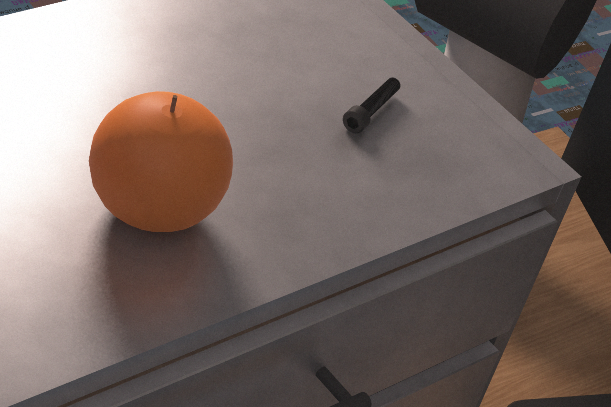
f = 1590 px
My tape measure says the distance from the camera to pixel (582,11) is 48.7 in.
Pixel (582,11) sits 48.7 in from the camera.
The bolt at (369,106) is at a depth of 39.2 in.
